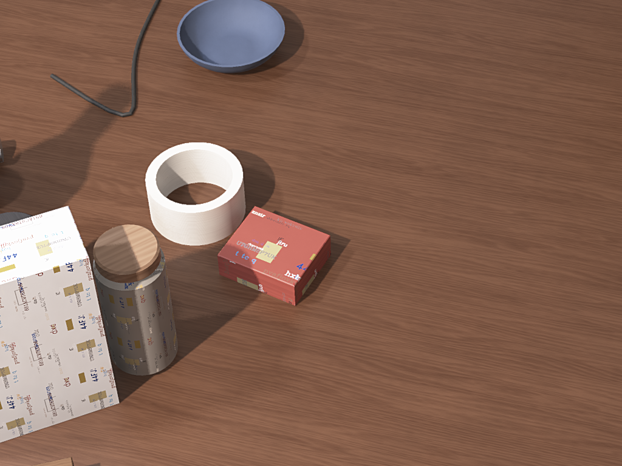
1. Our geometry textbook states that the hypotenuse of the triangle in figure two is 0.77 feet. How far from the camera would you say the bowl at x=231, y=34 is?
Around 5.5 feet.
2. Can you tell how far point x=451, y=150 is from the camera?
Roughly 5.1 feet from the viewpoint.
